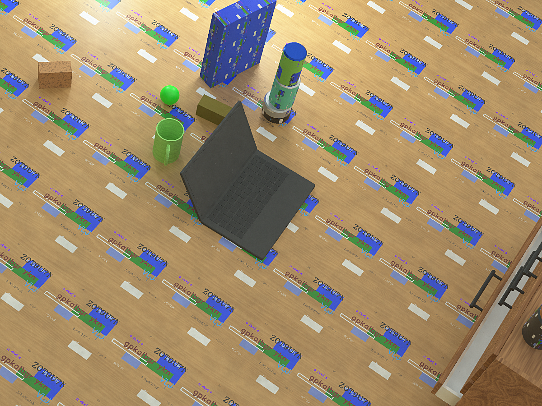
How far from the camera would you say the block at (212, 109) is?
3.26 m
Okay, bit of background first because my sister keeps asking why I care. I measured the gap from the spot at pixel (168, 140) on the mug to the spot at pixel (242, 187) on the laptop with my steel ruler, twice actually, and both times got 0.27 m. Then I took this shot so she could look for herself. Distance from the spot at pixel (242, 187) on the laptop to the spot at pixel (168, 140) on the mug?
0.27 m
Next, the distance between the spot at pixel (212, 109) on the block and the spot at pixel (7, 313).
0.89 m
